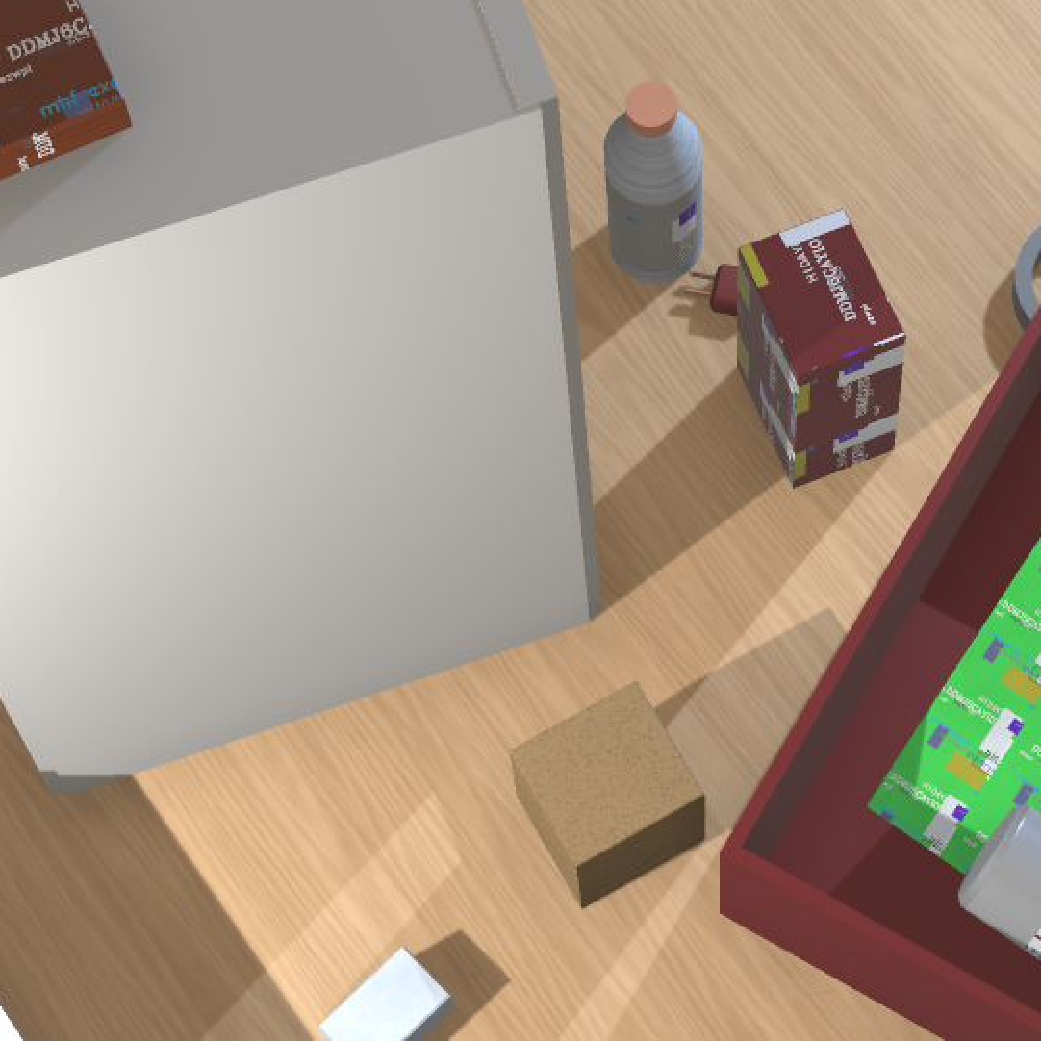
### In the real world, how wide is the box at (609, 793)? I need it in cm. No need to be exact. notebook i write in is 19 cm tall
9

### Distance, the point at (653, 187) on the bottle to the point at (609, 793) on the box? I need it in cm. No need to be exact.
36

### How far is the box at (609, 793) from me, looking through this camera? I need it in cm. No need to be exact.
203

